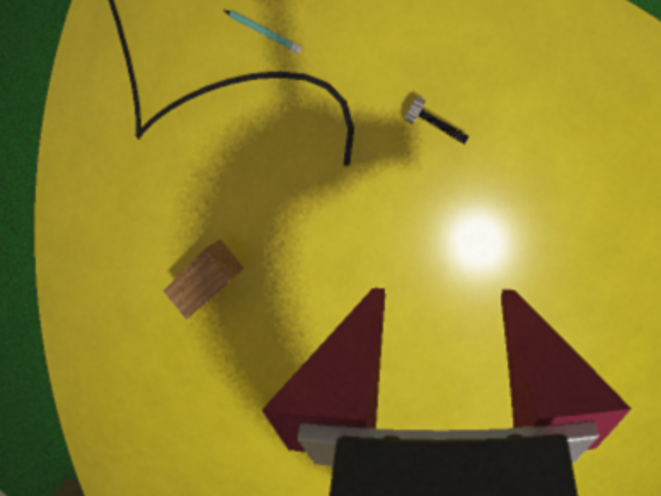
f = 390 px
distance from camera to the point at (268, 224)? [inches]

14.6 inches

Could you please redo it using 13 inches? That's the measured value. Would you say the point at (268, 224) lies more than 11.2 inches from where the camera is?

yes

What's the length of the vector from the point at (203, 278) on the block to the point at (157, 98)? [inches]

6.5 inches

